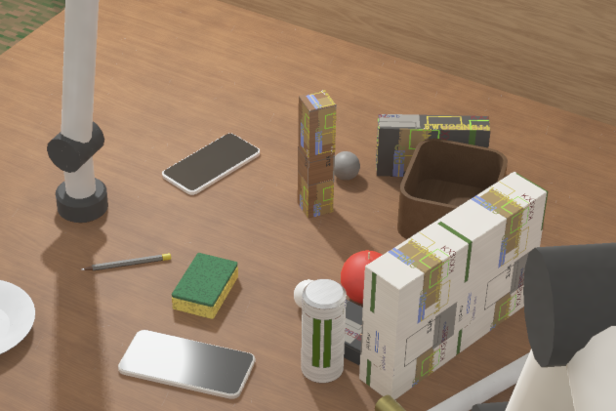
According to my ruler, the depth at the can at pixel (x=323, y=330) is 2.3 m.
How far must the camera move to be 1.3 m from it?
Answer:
1 m
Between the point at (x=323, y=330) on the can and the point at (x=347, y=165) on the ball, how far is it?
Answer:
around 0.57 m
